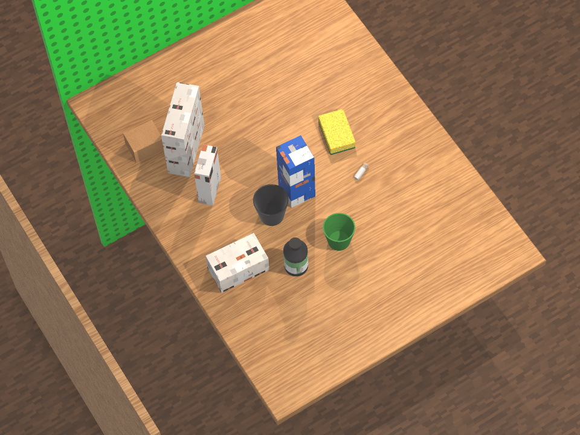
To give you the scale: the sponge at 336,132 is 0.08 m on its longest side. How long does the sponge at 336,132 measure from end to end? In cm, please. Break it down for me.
Physical size = 8.0 cm, as given
There's nothing to calculate: the length is 8.0 cm.
